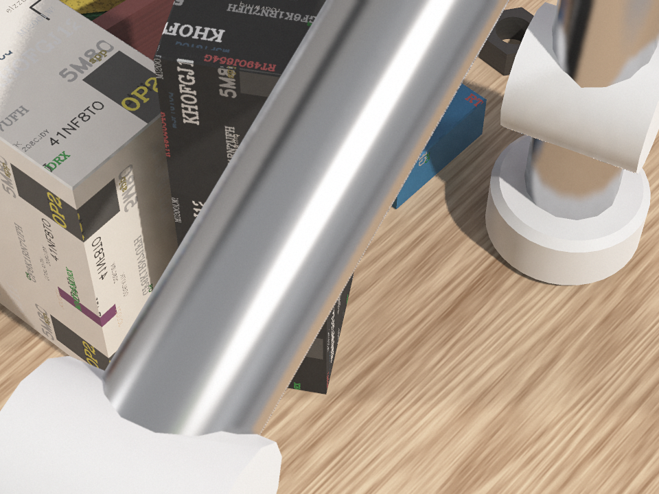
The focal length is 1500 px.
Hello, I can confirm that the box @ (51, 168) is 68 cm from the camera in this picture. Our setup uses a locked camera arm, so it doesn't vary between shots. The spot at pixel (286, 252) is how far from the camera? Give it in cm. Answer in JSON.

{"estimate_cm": 46.7}

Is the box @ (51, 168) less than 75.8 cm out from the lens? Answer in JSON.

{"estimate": true}

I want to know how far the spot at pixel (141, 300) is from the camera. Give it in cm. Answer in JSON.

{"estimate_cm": 78.3}

